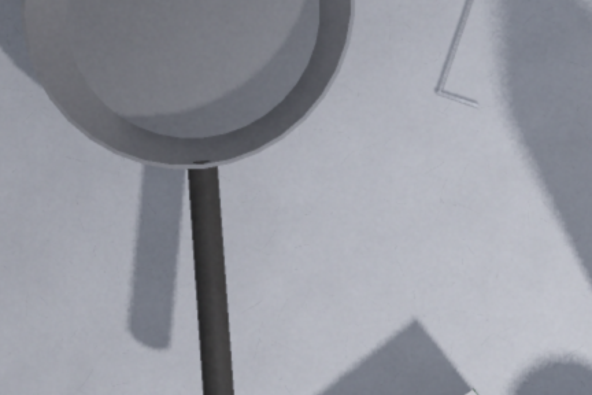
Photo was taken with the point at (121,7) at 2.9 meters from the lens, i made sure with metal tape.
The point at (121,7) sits 2.9 meters from the camera.
